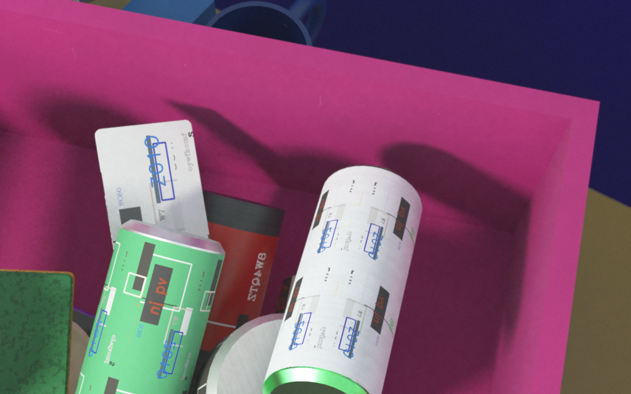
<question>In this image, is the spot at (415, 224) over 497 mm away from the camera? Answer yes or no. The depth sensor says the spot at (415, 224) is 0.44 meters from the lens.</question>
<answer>No.</answer>
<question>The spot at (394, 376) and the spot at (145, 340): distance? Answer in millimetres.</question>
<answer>Straight line: 140 mm.</answer>
